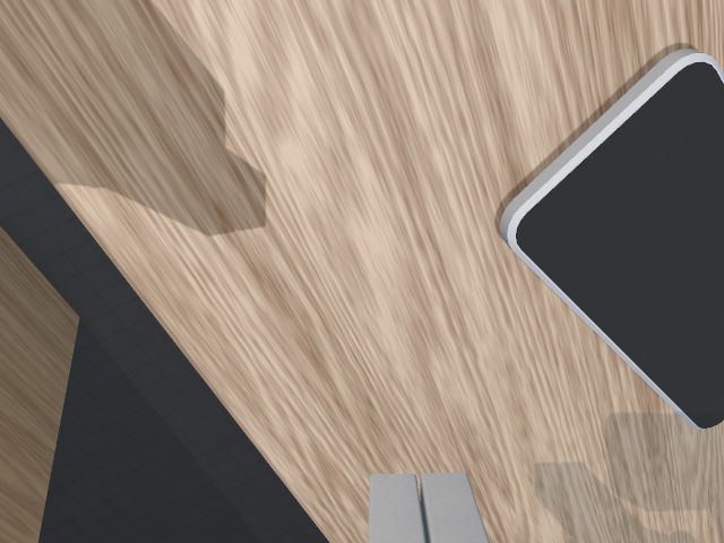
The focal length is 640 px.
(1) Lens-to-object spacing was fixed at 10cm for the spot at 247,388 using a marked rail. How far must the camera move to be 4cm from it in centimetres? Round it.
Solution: 6cm
